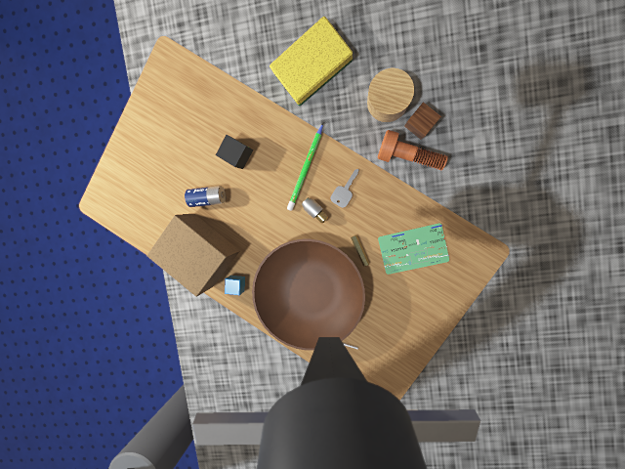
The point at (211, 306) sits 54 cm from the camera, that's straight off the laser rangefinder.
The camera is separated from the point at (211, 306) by 54 cm.
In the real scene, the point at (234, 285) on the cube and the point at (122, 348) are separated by 140.7 cm, point to point.
